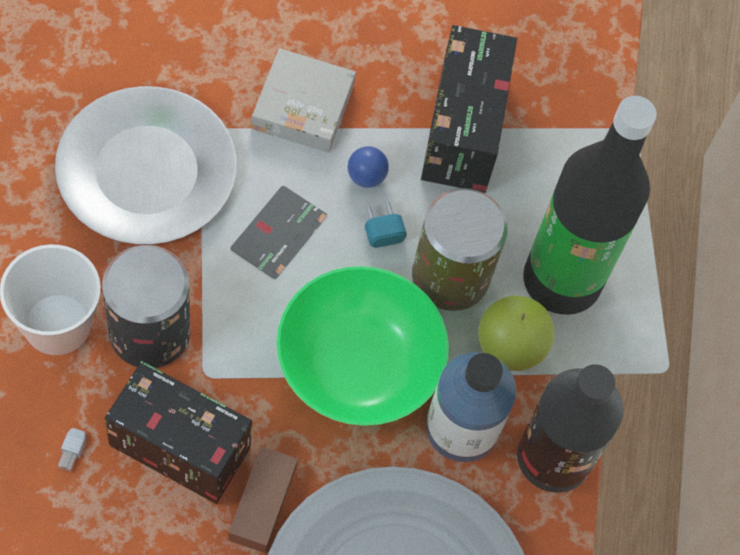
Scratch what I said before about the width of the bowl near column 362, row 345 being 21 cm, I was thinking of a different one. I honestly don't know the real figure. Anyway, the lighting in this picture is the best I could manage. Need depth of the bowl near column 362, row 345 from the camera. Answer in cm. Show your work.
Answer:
True size ≈ 15.1 cm
Edge pixels: (284, 311), (439, 378)
Apparent size = √((439 - 284)² + (378 - 311)²) = 169 px
Focal length ≈ 1650 px
Distance = focal length · true size / apparent size = 1650 · 15.1 / 169 = 147.4 cm
